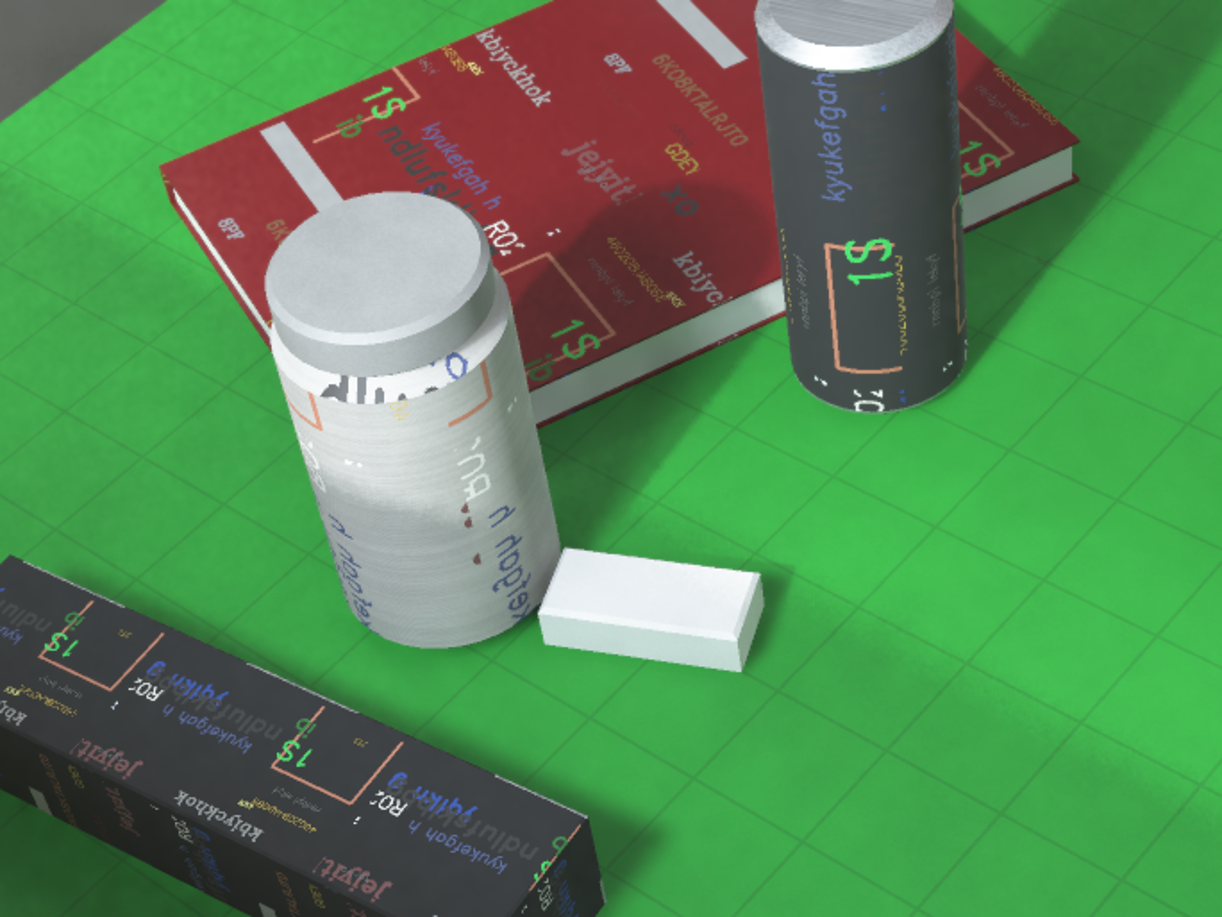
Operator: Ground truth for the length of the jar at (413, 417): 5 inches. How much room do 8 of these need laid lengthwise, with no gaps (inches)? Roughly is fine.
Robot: 40 inches
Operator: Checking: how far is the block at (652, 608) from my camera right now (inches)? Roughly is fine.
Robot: ~29 inches
